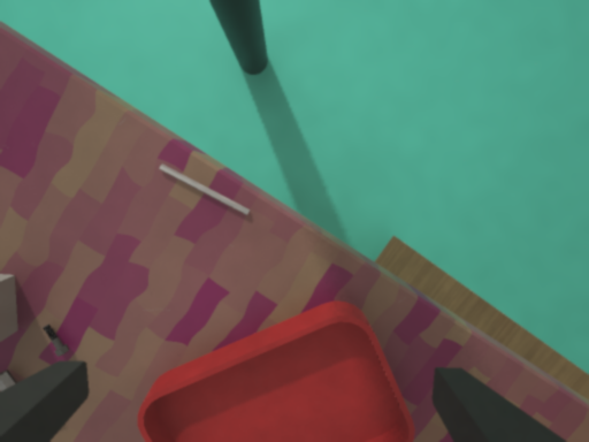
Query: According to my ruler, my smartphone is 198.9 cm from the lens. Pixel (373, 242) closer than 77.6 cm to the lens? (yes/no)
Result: no
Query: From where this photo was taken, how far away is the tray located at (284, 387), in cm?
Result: It's roughly 22.2 cm from the lens.
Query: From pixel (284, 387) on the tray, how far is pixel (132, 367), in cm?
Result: It's about 9.6 cm.
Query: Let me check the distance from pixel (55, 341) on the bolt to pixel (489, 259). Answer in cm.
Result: Around 128.8 cm, point to point.
